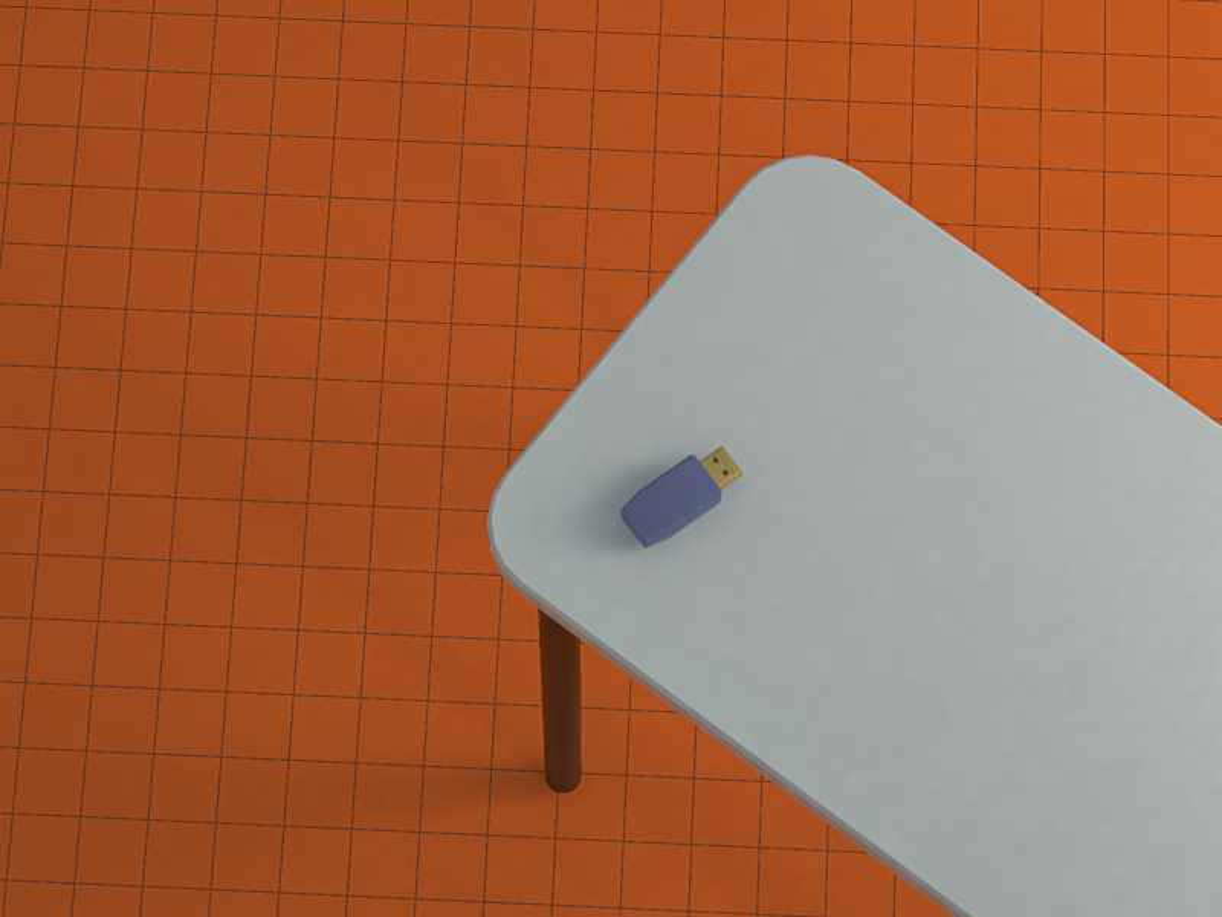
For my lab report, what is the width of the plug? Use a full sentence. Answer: The width across the plug works out to 13 mm.
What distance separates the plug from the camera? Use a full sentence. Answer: Along the camera's viewing axis, the plug is 909 mm out.
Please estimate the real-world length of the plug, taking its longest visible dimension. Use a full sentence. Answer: The span of the plug along its longest direction is 28 mm.
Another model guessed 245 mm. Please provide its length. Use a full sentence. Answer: The true length of the plug, not its pixel size, is 28 mm.
